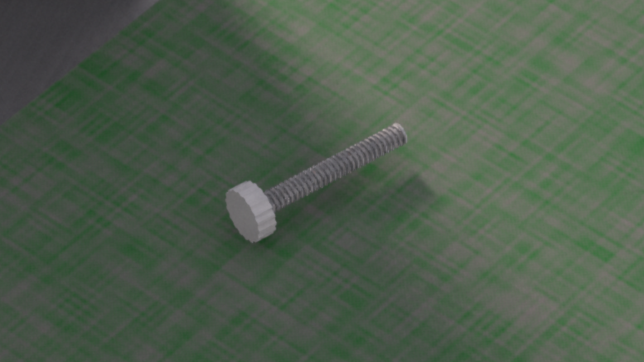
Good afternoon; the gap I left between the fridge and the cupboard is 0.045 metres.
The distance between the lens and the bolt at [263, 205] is 0.689 metres.
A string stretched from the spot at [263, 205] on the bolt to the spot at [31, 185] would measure 0.041 metres.
